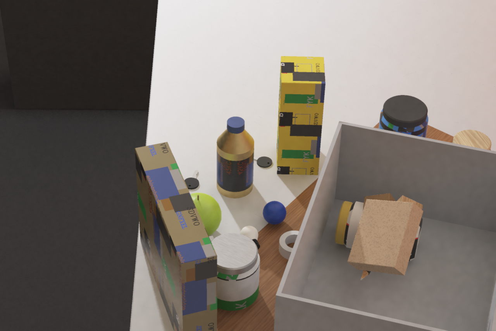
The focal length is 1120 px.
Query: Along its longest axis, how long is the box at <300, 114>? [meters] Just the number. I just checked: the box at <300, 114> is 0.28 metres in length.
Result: 0.28
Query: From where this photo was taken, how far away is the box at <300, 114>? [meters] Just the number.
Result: 2.47
